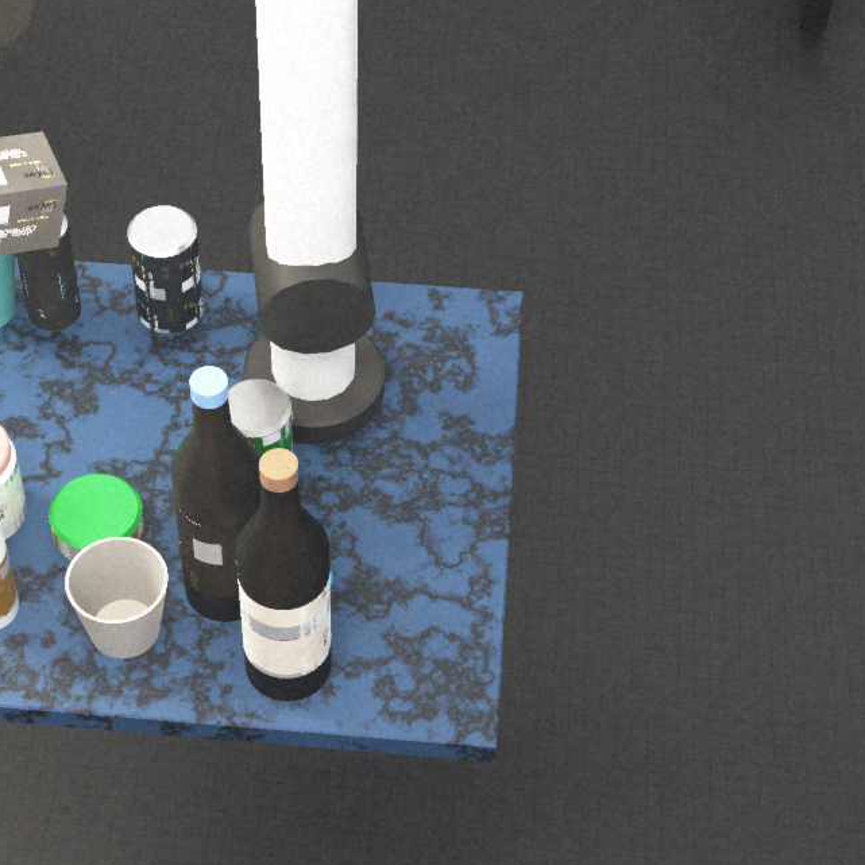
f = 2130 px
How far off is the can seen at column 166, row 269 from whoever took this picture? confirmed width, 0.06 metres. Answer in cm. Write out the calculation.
True span = 6.0 cm, as given
Opposite edges: (132, 273), (199, 265)
Span in the image = sqrt((199 - 132)**2 + (273 - 265)**2) = 67 px
Depth = focal length * true span / span in the image = 2130 * 6.0 / 67 = 190.7 cm
